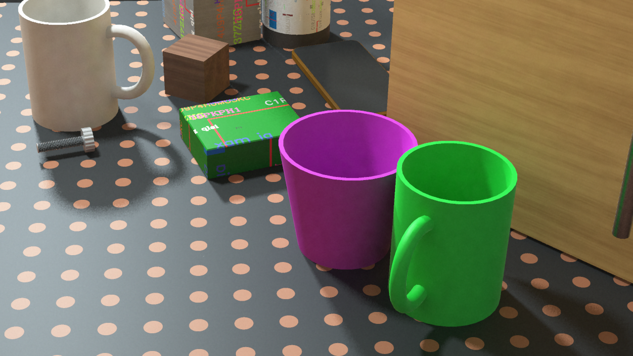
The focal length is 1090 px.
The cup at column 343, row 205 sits 688 mm from the camera.
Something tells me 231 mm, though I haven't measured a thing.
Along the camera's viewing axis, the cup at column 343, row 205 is 688 mm out.
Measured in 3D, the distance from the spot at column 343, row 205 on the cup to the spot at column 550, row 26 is 171 mm.
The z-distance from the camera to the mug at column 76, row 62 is 844 mm.
